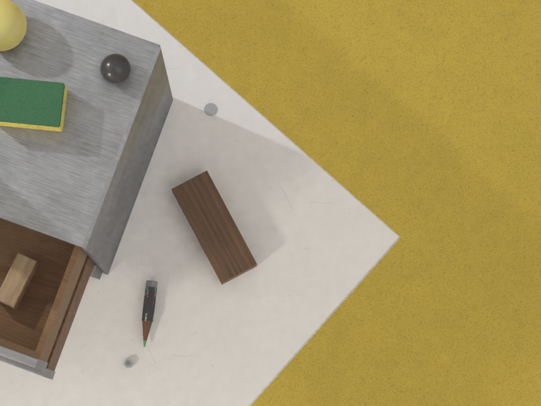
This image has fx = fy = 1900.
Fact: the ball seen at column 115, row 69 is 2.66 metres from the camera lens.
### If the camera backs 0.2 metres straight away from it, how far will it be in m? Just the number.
2.86

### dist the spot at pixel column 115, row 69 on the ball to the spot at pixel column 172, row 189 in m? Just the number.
0.44

